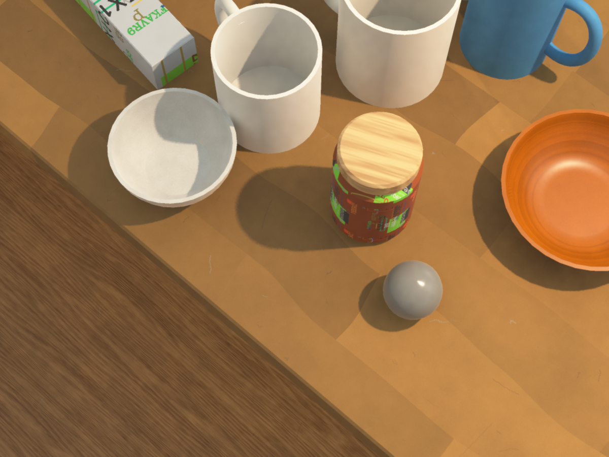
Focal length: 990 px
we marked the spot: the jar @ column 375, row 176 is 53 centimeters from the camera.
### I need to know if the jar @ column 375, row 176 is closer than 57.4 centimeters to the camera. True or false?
True.

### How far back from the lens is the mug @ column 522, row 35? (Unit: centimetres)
59.9 centimeters.

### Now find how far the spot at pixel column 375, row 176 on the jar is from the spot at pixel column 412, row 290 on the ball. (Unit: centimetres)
7.2 centimeters.

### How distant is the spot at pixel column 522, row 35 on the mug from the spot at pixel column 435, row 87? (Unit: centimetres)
6.8 centimeters.

